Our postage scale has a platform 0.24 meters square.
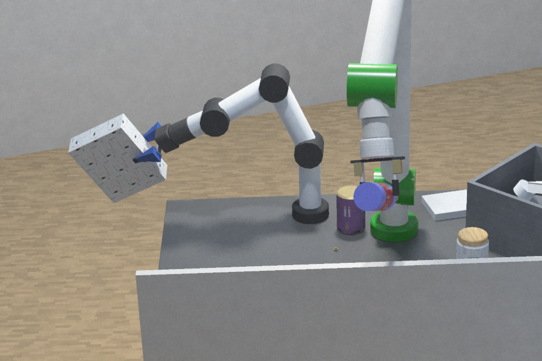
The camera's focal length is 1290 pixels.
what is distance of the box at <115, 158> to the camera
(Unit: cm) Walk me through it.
True span ≈ 21.8 cm
Edges: (92, 128), (143, 189)
Span in pixels = √((143 − 92)² + (189 − 128)²) = 80 px
Depth = focal length × true span / span in pixels = 1290 × 21.8 / 80 = 351.5 cm
